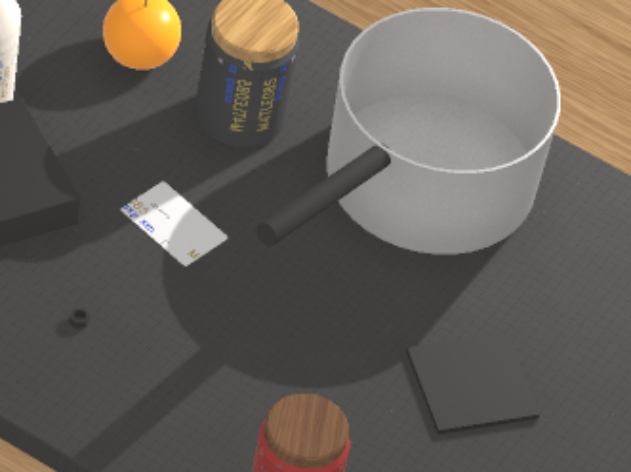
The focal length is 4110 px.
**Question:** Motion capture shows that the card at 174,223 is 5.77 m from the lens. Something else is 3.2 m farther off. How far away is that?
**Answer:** 8.97 m

